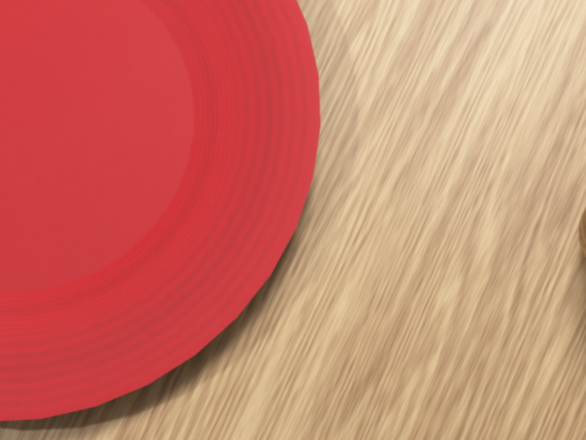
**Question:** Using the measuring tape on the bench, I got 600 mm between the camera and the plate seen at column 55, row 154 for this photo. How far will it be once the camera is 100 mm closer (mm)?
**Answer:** 500 mm.

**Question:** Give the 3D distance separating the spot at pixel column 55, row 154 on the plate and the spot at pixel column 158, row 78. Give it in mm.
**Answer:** Approx. 51 mm.

